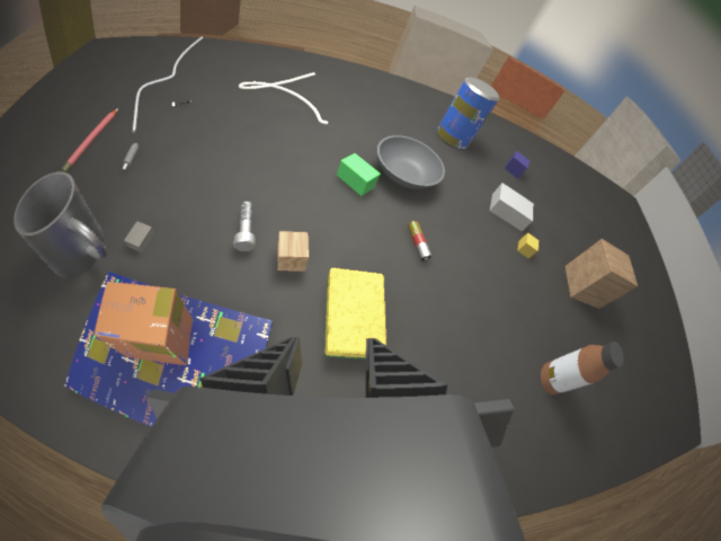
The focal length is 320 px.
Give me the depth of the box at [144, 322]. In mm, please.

192

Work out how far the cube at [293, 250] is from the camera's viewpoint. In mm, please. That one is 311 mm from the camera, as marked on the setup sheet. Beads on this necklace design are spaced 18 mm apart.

311

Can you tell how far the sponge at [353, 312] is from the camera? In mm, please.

302

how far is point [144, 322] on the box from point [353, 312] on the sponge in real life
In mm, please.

184

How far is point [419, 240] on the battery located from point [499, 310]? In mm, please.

138

